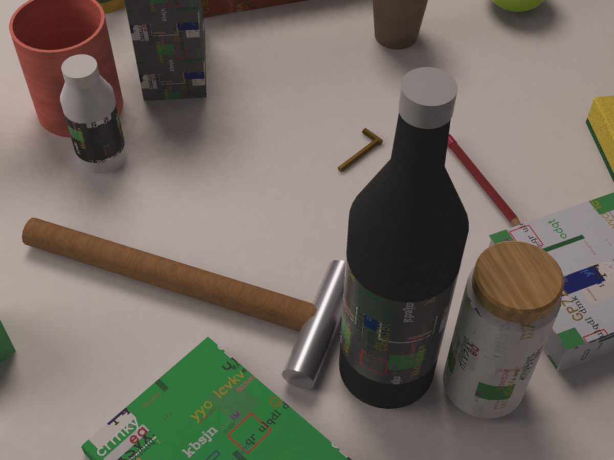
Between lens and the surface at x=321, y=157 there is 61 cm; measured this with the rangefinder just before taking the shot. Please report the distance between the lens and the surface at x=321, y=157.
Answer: 61 cm
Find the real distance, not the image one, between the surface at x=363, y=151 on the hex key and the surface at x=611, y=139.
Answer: 16 cm
